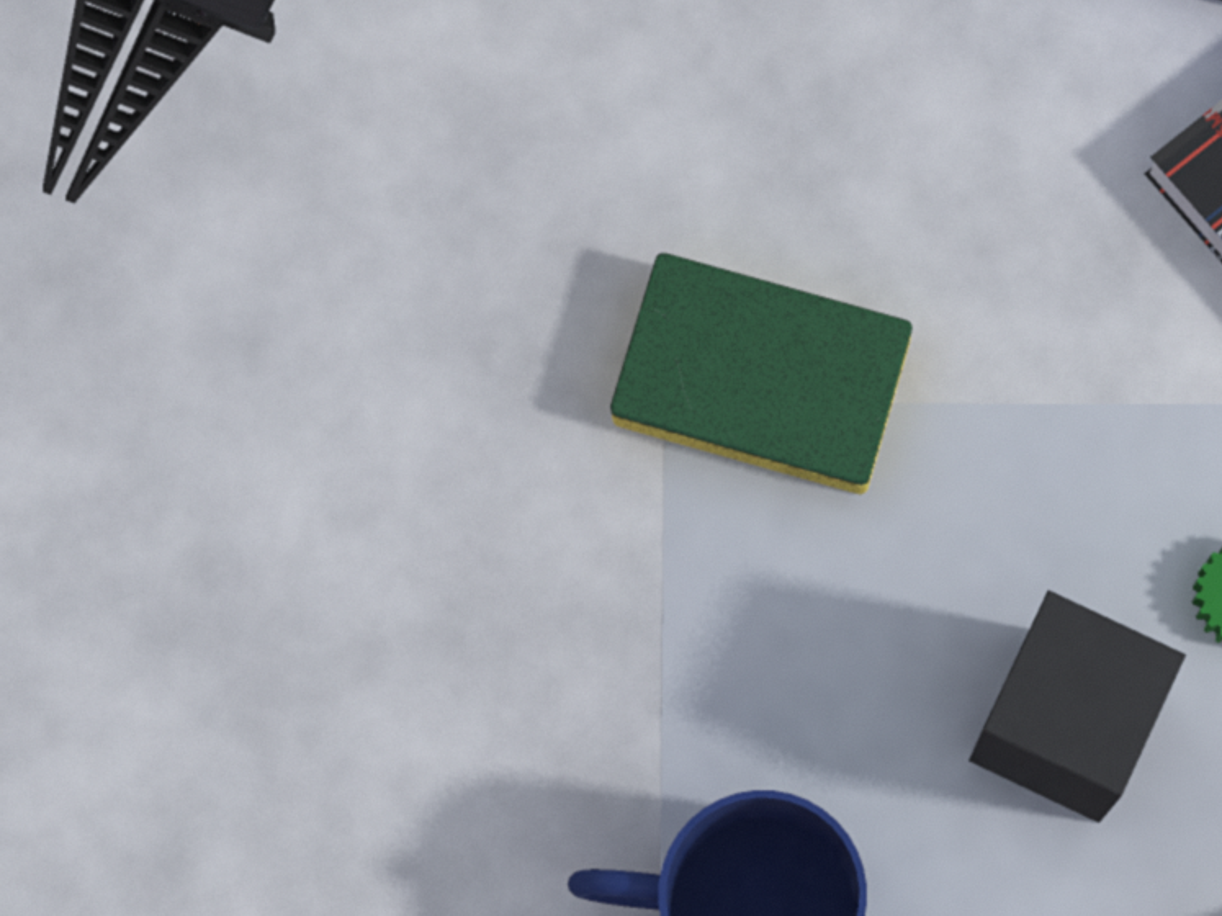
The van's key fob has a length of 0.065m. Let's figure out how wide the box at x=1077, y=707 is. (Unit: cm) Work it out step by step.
Depth ≈ 133.1 cm
Endpoints: (1009, 676), (1146, 740)
Size in the image = √((1146 - 1009)² + (740 - 676)²) = 151 px
Focal length ≈ 3500 px
Real size = depth · size in the image / focal length = 133.1 · 151 / 3500 = 5.7 cm
